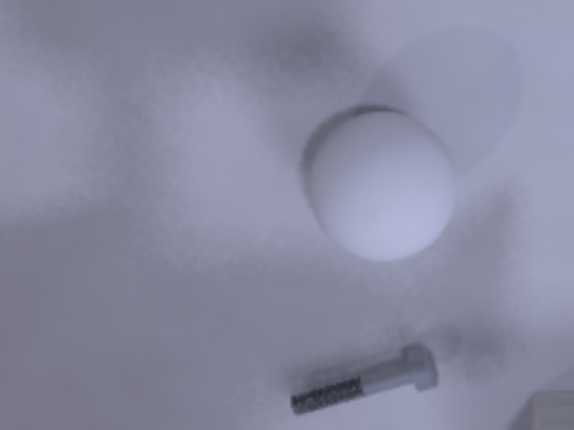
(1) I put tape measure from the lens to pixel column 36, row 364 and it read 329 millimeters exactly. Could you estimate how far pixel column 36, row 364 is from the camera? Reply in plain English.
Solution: Depth: 329 millimeters.
